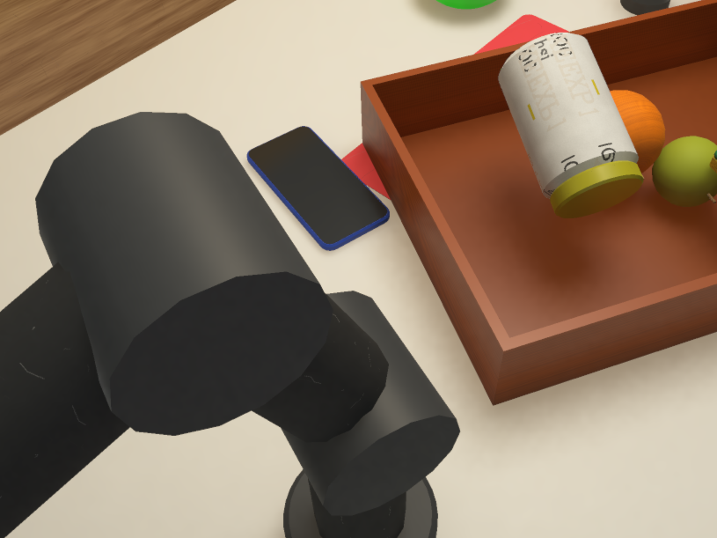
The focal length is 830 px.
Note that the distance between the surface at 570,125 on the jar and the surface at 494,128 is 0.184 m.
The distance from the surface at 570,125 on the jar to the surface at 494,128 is 0.184 m.
